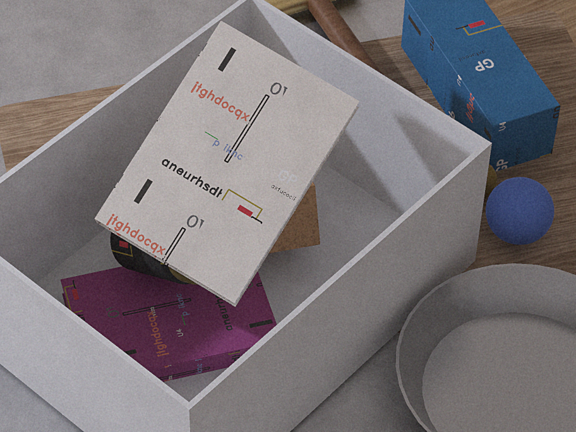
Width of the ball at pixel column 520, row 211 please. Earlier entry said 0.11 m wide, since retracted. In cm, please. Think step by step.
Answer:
Depth: about 183.5 cm
Edge pixels: (486, 210), (554, 210)
Span in the image = 554 - 486 = 68 px
Focal length: about 1890 px
Physical span = depth * span in the image / focal length = 183.5 * 68 / 1890 = 6.6 cm
